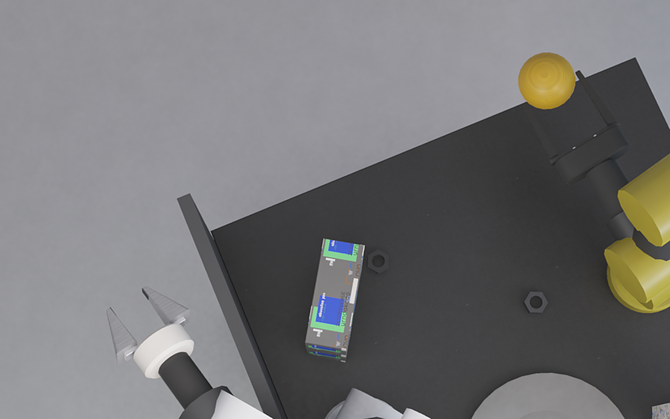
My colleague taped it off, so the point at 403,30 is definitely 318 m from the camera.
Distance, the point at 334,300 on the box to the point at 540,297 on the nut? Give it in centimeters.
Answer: 38 centimetres
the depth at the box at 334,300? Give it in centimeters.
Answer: 195 centimetres
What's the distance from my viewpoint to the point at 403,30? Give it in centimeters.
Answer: I think there's been a mix-up: it looks like 318 centimetres, not 318 m.
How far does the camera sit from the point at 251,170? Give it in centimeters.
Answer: 311 centimetres
